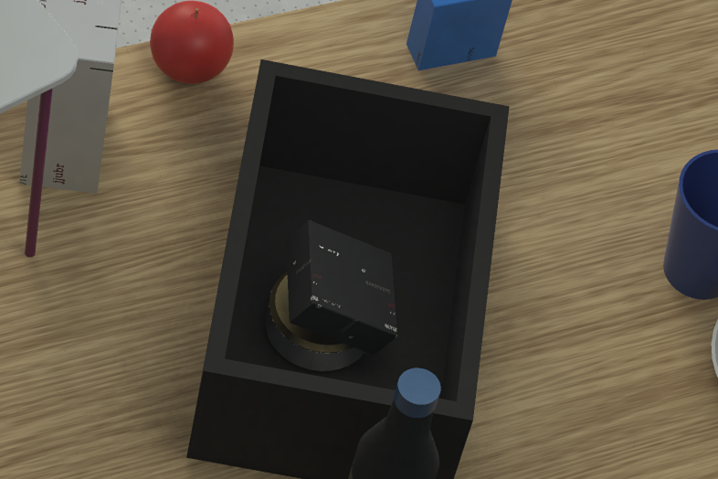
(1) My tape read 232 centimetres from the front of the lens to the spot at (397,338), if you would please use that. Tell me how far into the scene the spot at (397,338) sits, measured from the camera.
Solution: 232 centimetres
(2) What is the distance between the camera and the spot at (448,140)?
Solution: About 234 centimetres
